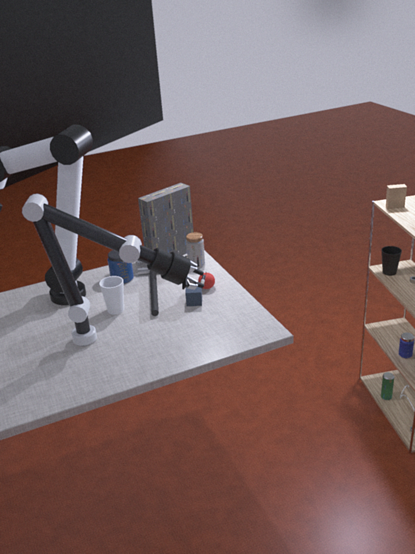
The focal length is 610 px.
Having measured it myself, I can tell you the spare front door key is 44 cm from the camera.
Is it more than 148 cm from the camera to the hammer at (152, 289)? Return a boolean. true
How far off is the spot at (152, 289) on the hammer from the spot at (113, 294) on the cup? They're about 18 cm apart.
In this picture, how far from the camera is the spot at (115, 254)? The spot at (115, 254) sits about 219 cm away.
